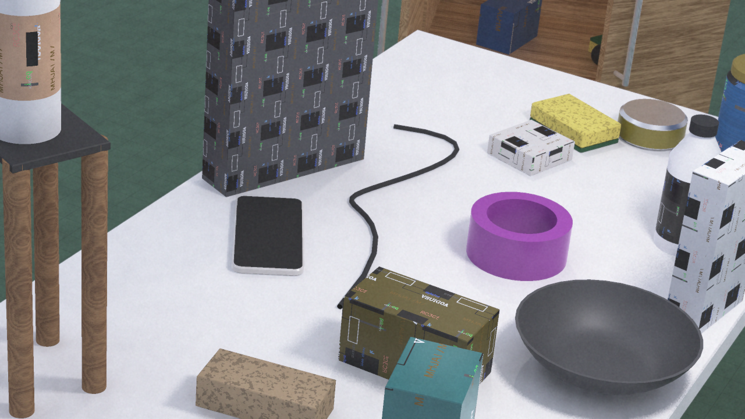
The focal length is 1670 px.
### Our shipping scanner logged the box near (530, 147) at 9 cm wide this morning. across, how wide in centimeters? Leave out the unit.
9

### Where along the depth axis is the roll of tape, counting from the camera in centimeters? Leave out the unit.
185

